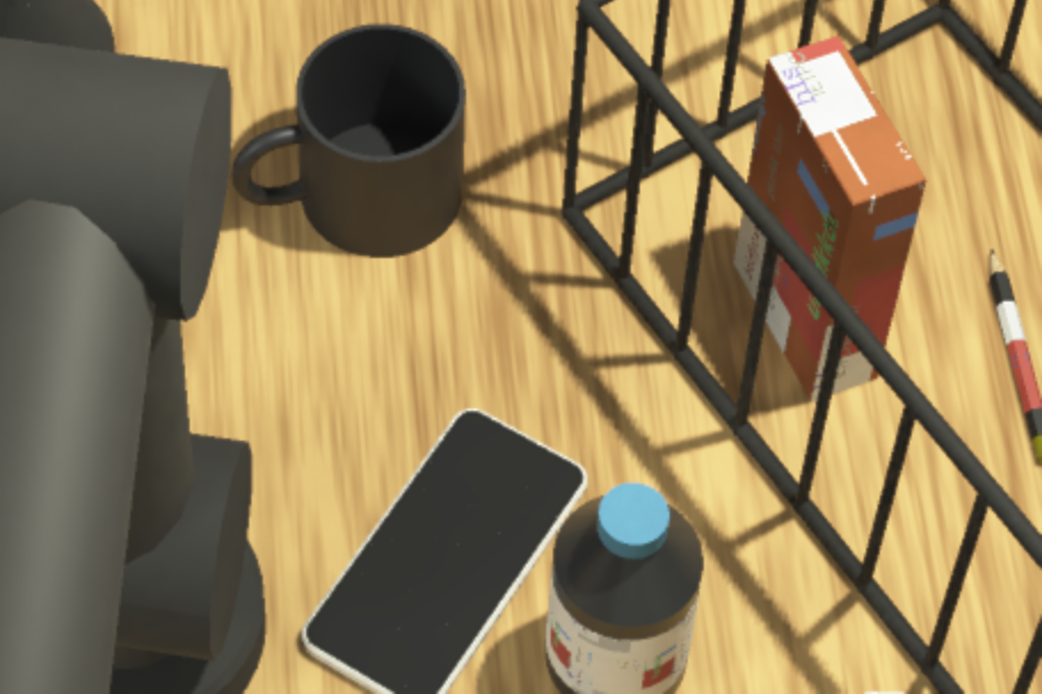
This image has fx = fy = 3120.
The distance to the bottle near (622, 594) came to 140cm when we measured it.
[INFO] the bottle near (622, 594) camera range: 140cm
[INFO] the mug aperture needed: 10cm
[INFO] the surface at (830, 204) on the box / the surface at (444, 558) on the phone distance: 26cm
